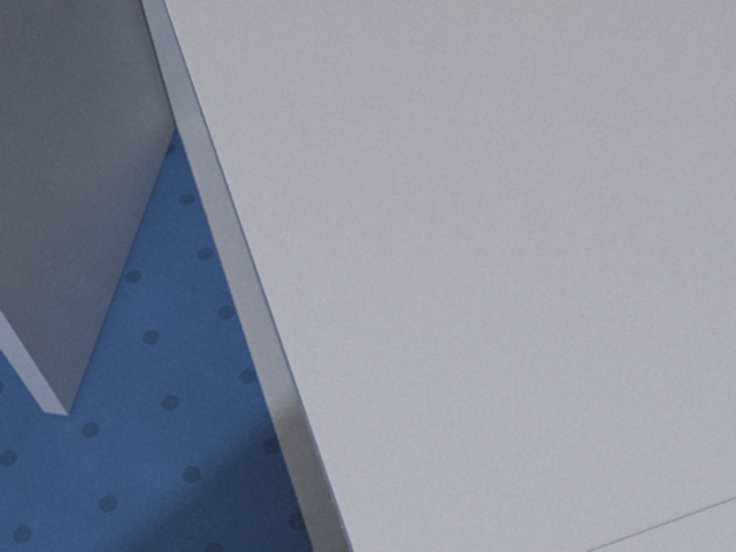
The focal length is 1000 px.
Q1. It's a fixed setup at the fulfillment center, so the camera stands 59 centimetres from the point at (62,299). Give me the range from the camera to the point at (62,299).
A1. 59 centimetres.

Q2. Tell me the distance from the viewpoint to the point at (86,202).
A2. 60.7 centimetres.

